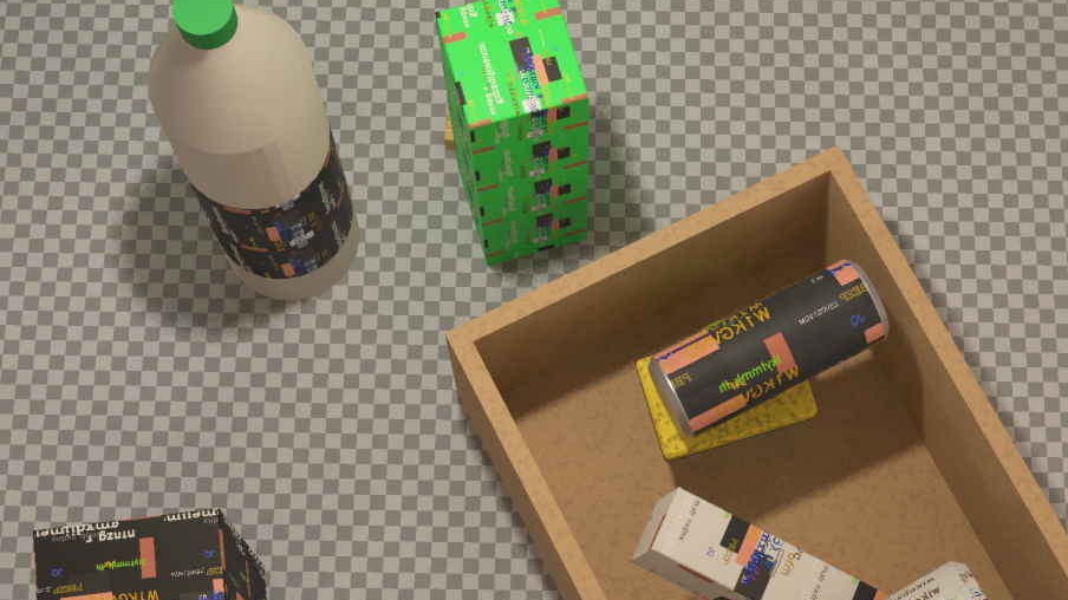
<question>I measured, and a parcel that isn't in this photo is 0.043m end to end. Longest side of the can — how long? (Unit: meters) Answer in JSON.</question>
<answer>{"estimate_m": 0.136}</answer>
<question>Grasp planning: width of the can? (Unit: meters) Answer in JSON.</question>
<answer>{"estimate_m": 0.052}</answer>
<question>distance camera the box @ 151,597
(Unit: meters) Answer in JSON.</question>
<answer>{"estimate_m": 1.034}</answer>
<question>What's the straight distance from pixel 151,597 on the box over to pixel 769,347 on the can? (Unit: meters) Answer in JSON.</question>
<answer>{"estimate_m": 0.368}</answer>
